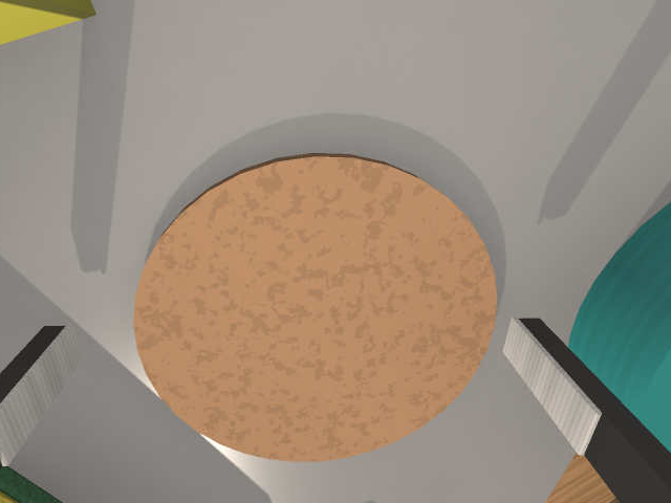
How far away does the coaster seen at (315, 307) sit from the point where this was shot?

Roughly 99 mm.

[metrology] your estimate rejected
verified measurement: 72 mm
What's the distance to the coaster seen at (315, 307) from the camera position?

The stated value is 72 mm.

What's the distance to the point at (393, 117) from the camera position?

That's 63 mm.

